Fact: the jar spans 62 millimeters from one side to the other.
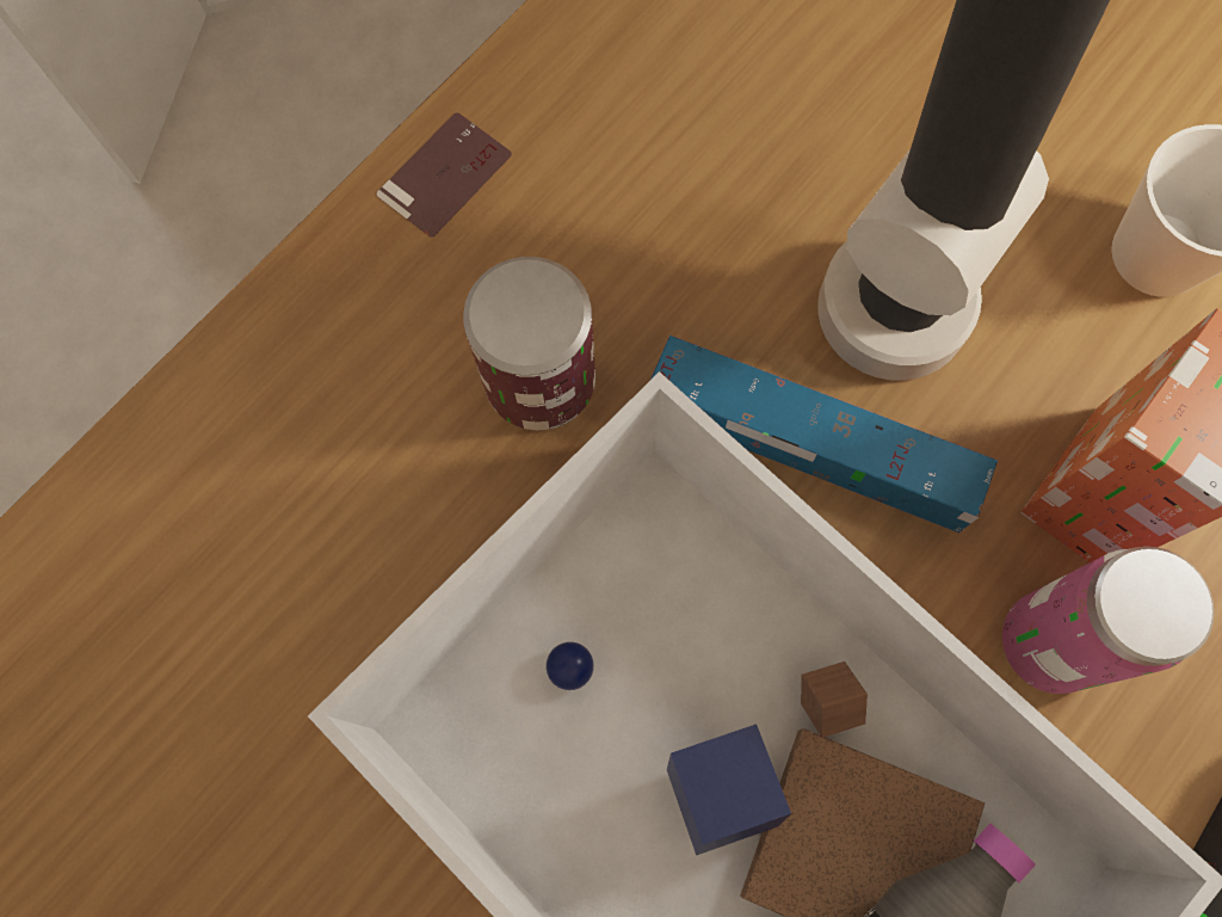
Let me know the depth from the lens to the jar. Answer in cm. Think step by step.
Physical size = 6.2 cm (your figure)
Edges: (1092, 561), (1122, 680)
Size in pixels = √((1122 - 1092)² + (680 - 561)²) = 123 px
Focal length ≈ 1150 px
Distance from the camera = focal length × physical size / size in pixels = 1150 × 6.2 / 123 = 58.0 cm
